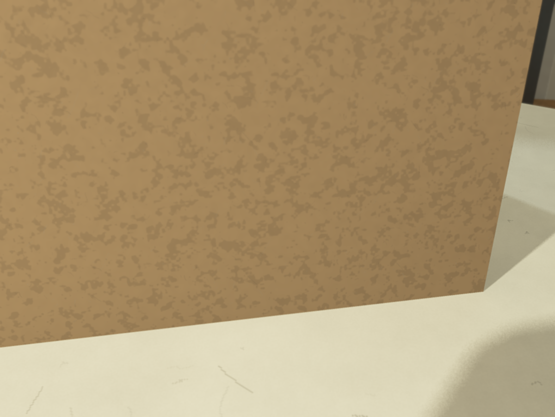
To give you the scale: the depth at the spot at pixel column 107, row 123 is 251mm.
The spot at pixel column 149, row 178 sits 267mm from the camera.
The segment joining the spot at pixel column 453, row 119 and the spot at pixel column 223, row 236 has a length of 130mm.
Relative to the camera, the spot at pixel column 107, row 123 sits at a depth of 251mm.
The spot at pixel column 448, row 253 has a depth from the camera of 318mm.
